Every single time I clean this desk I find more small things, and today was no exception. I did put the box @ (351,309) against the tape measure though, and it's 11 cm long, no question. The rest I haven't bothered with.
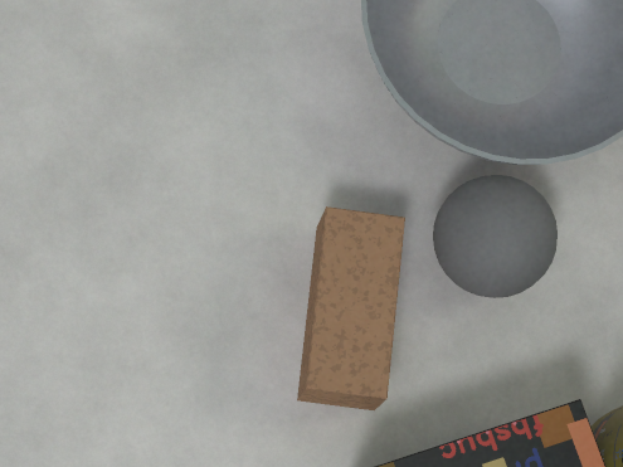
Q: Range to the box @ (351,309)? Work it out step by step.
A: Actual span ≈ 11.0 cm, as given
Edge pixels: (341, 405), (363, 211)
Span in pixels = sqrt((363 - 341)^2 + (405 - 211)^2) = 195 px
Focal length ≈ 1660 px
Distance from the camera = focal length * actual span / span in pixels = 1660 * 11.0 / 195 = 93.6 cm
